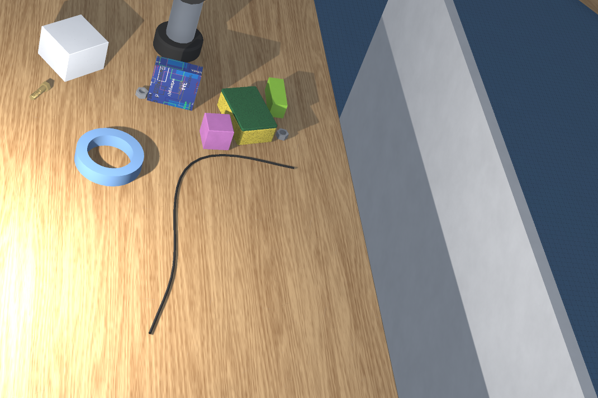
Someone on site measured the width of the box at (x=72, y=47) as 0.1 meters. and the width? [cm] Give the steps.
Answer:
True size = 10.0 cm (your figure)
No estimate is needed, so the answer is 10.0 cm.
